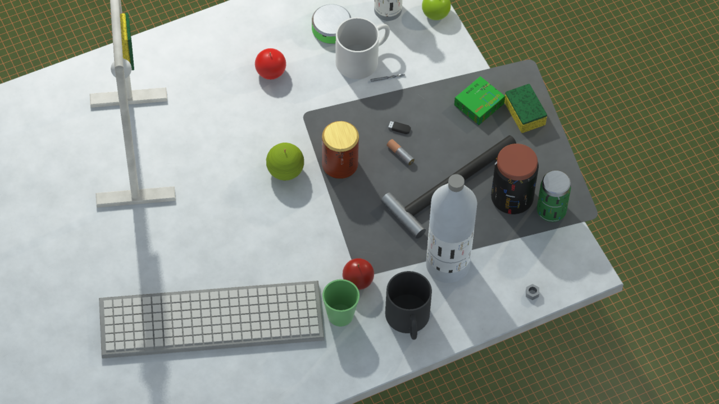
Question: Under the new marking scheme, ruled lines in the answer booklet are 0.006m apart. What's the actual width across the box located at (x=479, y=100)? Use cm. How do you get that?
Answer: Depth ≈ 463.6 cm
Edge pixels: (464, 113), (494, 87)
Size in pixels = √((494 − 464)² + (113 − 87)²) = 40 px
Focal length ≈ 2230 px
Physical size = depth × size in pixels / focal length = 463.6 × 40 / 2230 = 8.3 cm
